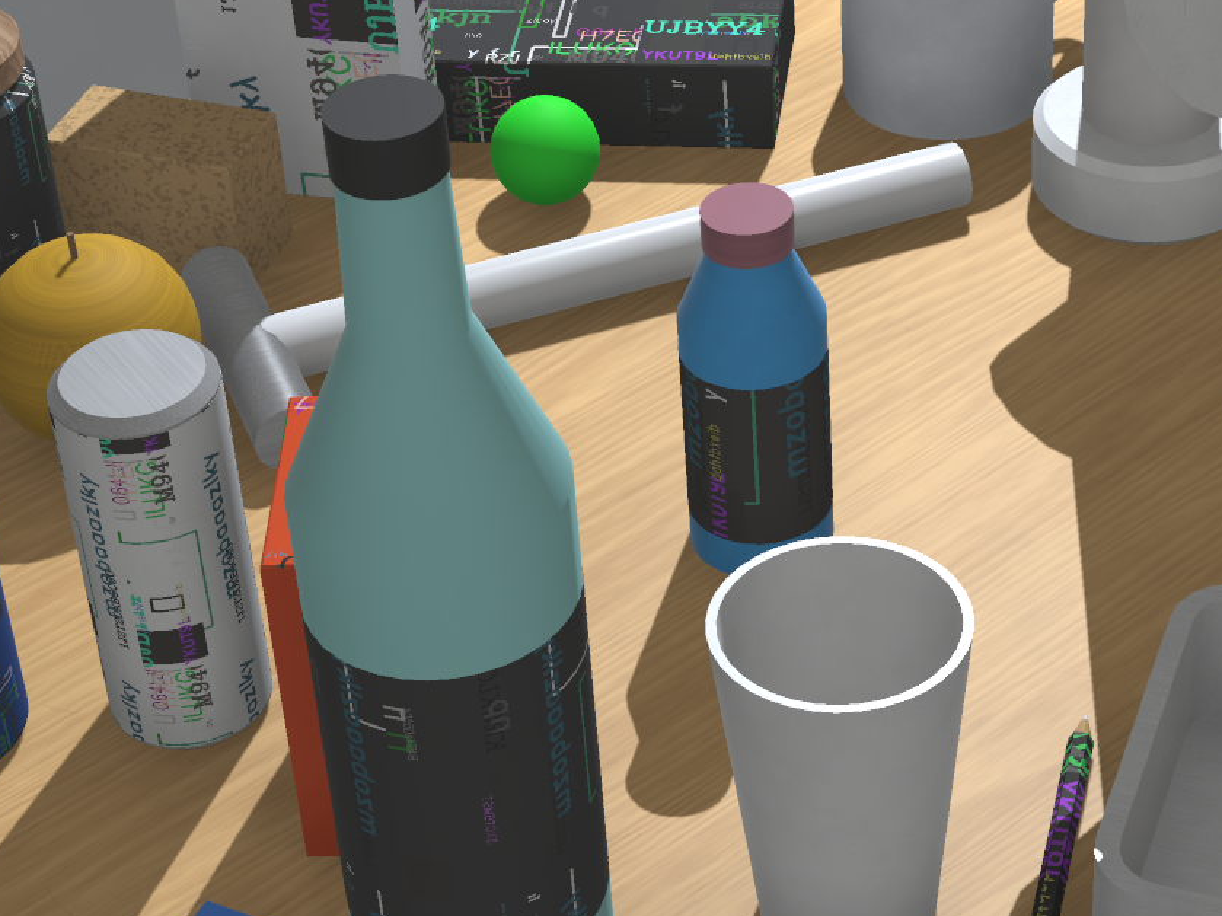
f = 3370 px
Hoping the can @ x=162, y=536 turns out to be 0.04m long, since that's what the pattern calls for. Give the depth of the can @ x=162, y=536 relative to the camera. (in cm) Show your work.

True span ≈ 13.9 cm
Edges: (124, 331), (194, 747)
Apparent span = √((194 − 124)² + (747 − 331)²) = 422 px
Distance = focal length × true span / apparent span = 3370 × 13.9 / 422 = 111.0 cm
